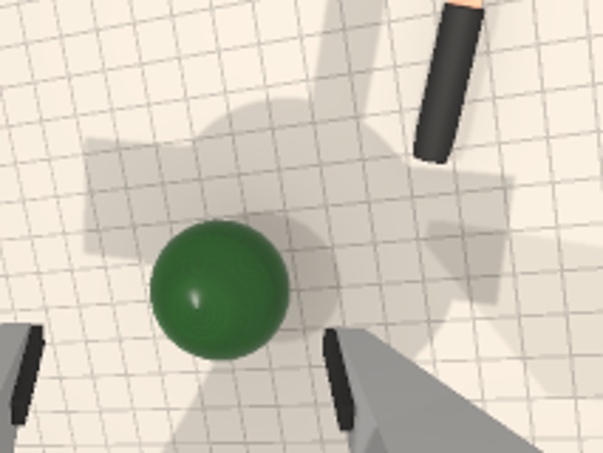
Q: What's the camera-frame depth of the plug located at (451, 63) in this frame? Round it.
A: 0.25 meters.
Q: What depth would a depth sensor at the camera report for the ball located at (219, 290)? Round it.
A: 0.25 meters.
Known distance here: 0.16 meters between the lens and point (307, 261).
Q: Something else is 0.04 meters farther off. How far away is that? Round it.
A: 0.2 meters.
